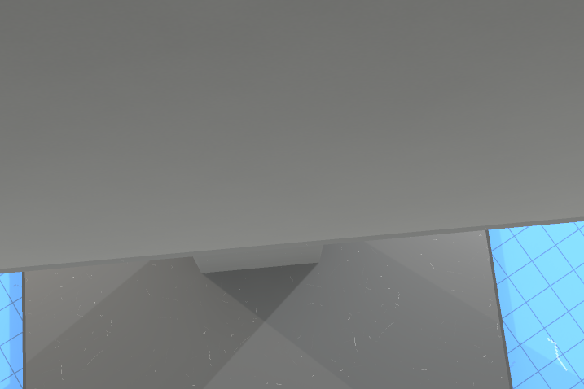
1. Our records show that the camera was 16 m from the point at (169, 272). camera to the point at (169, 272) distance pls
I think there's been a mix-up: it looks like 16in, not 16 m.
